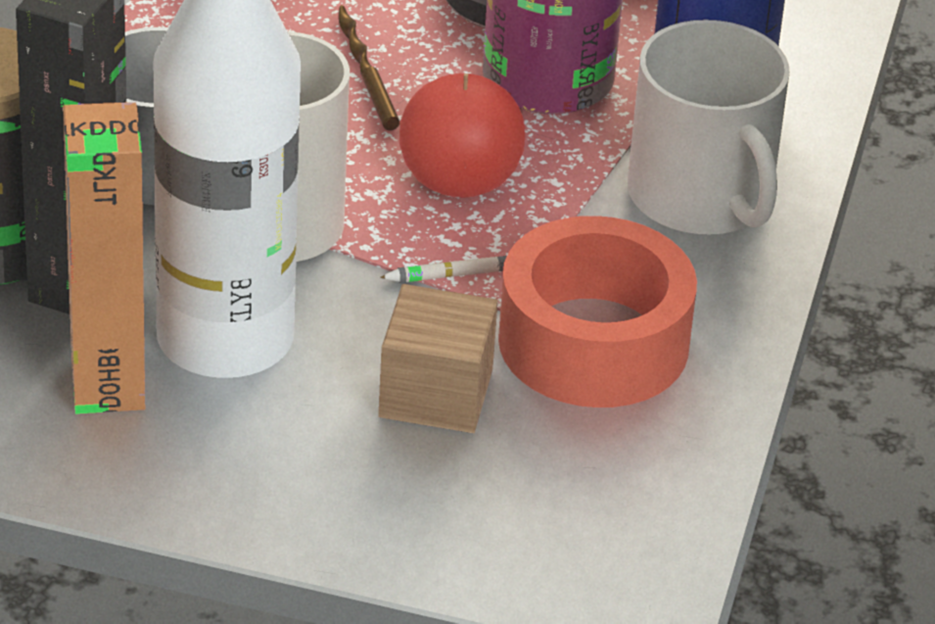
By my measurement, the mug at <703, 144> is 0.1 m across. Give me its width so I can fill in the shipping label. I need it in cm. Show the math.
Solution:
Real span = 10.0 cm (given)
So the width is 10.0 cm.
